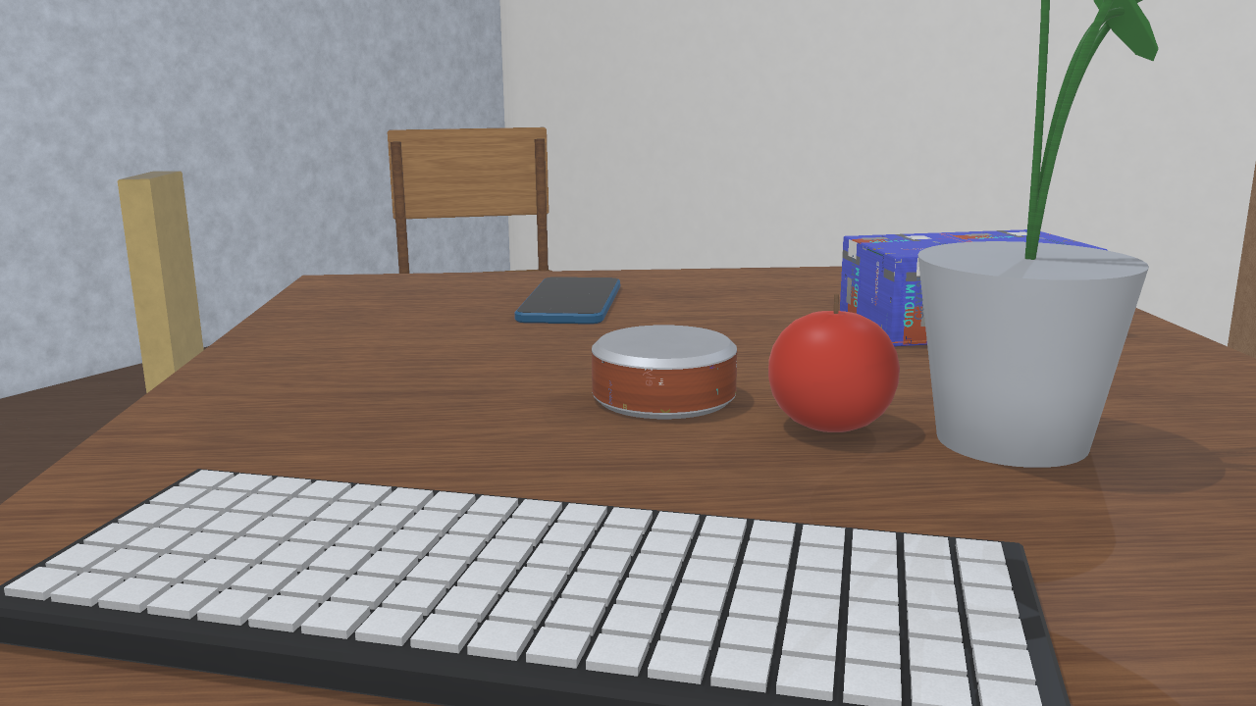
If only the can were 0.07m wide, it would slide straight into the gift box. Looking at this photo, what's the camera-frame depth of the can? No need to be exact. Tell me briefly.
Around 0.56m.

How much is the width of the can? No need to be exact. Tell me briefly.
It measures about 0.08m.

